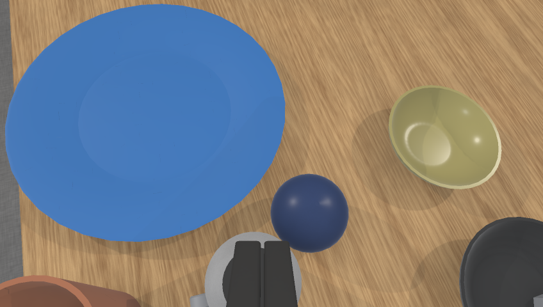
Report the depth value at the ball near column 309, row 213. ~234 millimeters
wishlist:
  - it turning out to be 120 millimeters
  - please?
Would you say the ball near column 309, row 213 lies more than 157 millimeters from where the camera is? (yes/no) yes
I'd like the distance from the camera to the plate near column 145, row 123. ~319 millimeters
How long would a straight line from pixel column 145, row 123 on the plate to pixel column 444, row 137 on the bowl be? ~322 millimeters
